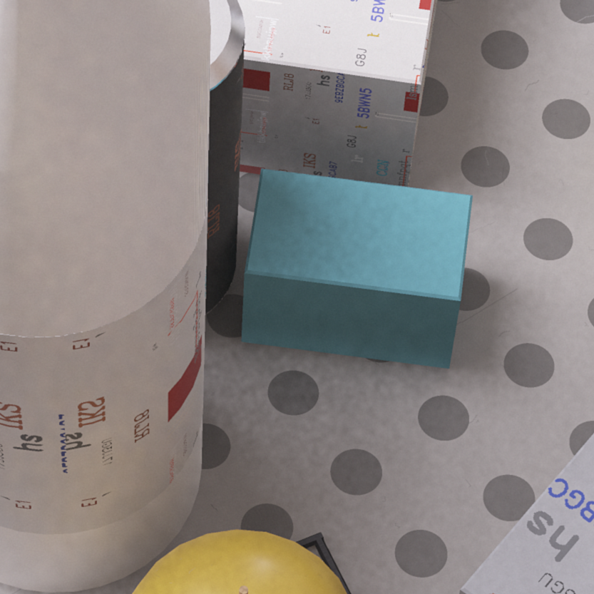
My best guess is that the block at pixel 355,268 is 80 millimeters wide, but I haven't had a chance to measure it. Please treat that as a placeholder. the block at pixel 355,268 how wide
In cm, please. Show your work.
Depth ≈ 91.1 cm
Endpoints: (247, 254), (462, 282)
Size in the image = √((462 − 247)² + (282 − 254)²) = 217 px
Focal length ≈ 2990 px
Real size = depth × size in the image / focal length = 91.1 × 217 / 2990 = 6.6 cm
